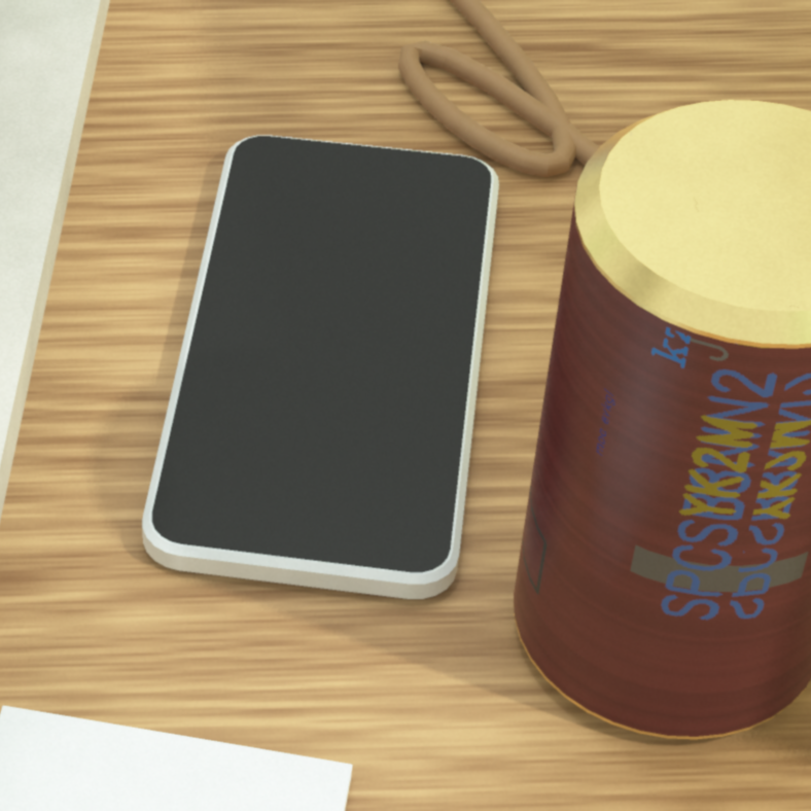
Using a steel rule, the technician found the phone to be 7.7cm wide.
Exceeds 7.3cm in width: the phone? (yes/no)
Yes
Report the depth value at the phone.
That's 63cm.
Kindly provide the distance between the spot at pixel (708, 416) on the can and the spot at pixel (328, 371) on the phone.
It comes to 16.4cm.
